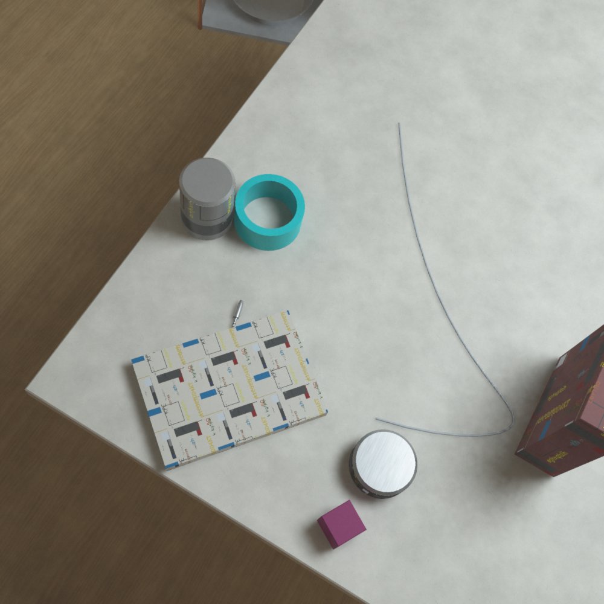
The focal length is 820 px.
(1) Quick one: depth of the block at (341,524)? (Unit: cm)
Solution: 100
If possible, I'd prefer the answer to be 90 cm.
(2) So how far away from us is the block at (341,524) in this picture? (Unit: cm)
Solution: 100
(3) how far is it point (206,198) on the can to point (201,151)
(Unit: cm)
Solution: 102.6
